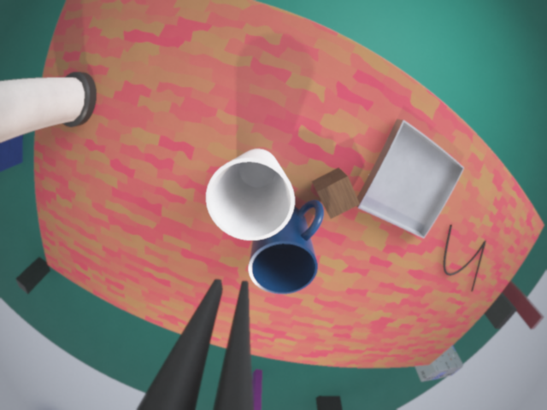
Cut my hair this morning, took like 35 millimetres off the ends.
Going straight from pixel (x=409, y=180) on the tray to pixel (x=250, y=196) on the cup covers 237 millimetres.
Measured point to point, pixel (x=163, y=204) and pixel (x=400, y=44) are 1290 millimetres apart.
